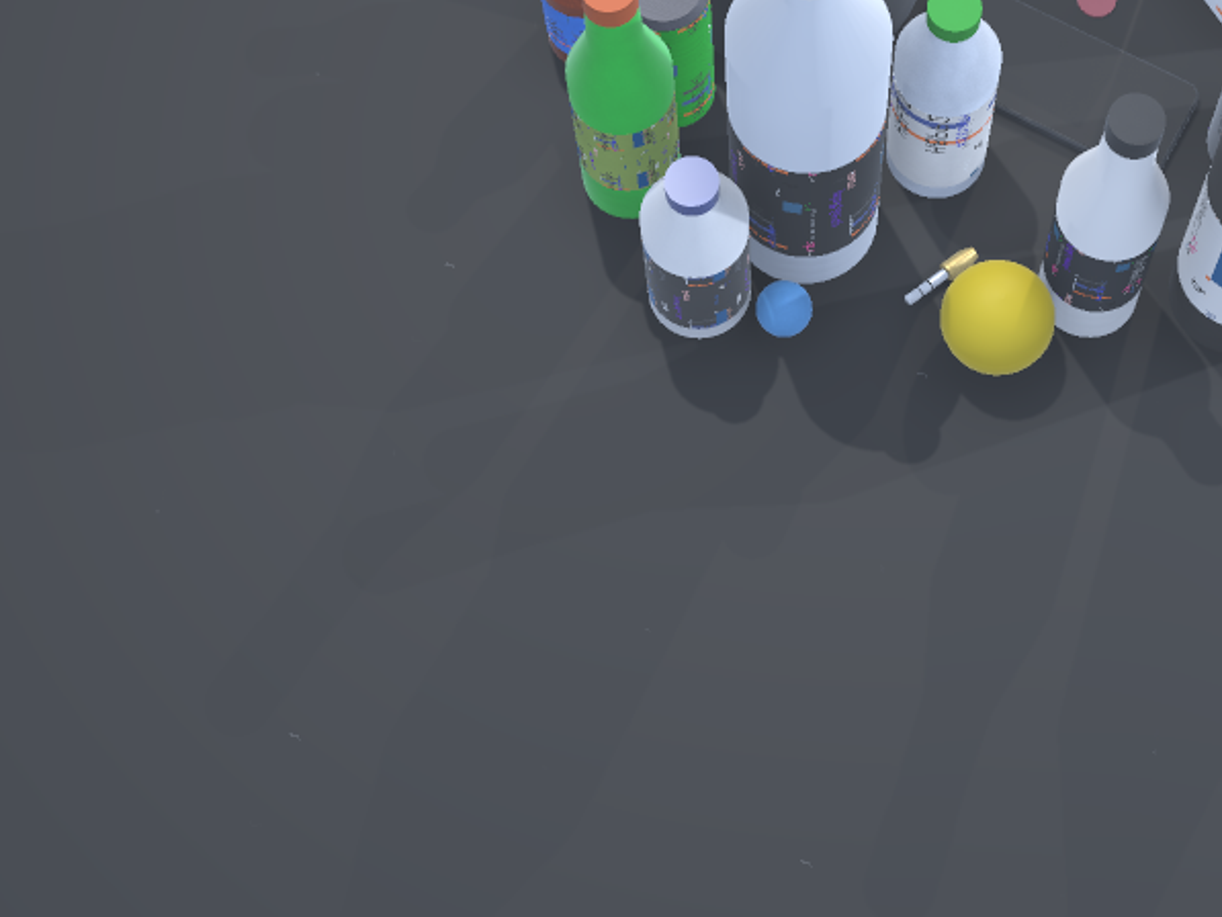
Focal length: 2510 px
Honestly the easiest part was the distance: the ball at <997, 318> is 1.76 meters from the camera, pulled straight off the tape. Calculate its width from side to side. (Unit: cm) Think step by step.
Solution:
Distance from the camera = 176.0 cm (as stated)
Endpoints: (940, 317), (1055, 317)
Size in pixels = 1055 − 940 = 115 px
Real size = distance from the camera × size in pixels / focal length = 176.0 × 115 / 2510 = 8.1 cm
